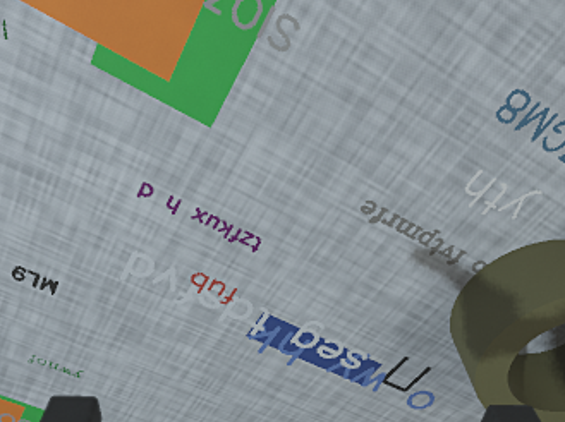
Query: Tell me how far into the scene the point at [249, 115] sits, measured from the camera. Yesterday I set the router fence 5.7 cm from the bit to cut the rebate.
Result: Depth: 25.1 cm.
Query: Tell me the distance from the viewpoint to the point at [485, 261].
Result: Somewhere near 29.7 cm.
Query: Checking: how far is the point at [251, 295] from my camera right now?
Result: Around 30.8 cm.
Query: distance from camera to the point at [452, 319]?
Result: It's about 31.4 cm away.
